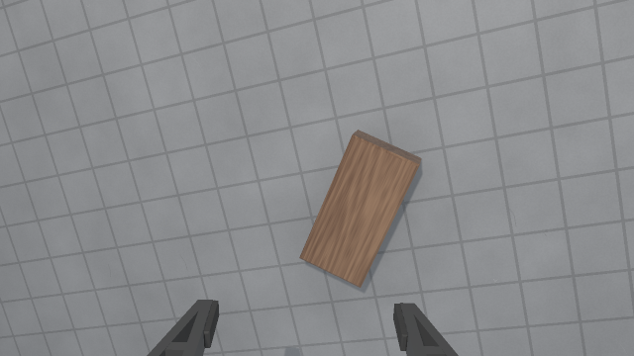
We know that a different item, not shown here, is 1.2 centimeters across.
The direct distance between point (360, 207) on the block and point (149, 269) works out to 14.9 centimeters.
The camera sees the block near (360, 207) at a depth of 28 centimeters.
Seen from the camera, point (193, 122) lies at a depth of 31.3 centimeters.
